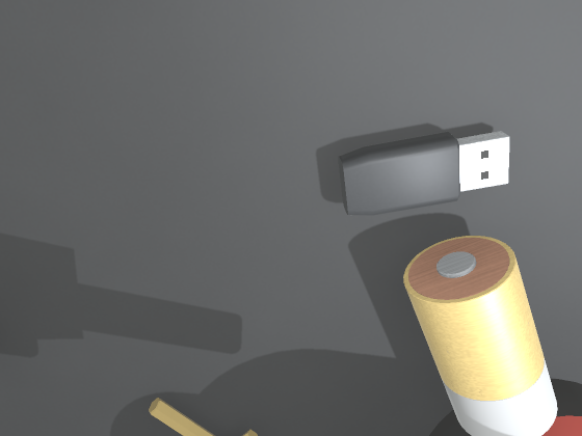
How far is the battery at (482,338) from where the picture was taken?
About 136 mm.
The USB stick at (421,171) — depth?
Somewhere near 135 mm.
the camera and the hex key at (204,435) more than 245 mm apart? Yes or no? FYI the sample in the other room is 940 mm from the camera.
no
